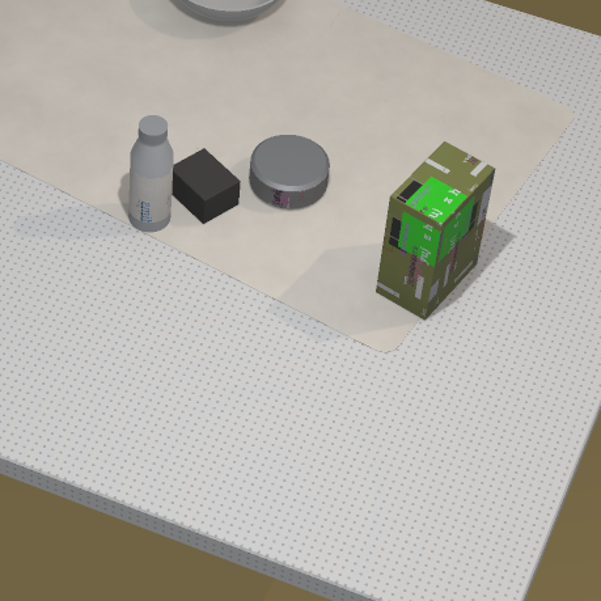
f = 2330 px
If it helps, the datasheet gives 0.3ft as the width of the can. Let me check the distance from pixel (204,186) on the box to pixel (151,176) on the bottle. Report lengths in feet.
0.3
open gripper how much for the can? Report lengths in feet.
0.3
